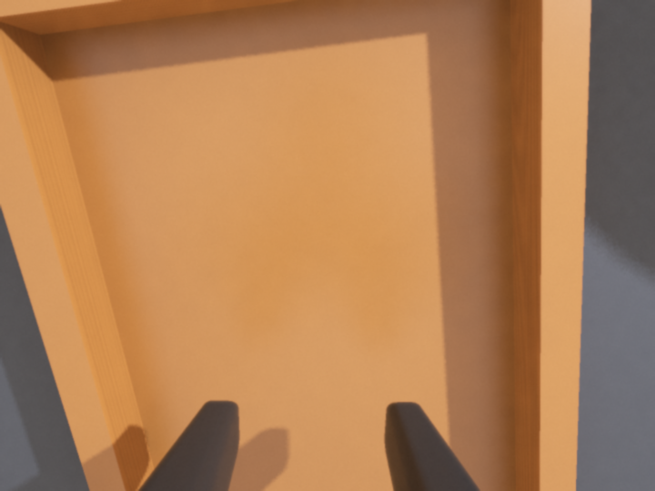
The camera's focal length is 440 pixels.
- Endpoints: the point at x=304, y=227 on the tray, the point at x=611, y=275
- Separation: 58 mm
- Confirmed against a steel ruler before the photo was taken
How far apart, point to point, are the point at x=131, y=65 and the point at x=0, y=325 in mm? approx. 57 mm
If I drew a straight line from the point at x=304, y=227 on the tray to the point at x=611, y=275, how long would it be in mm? 58 mm
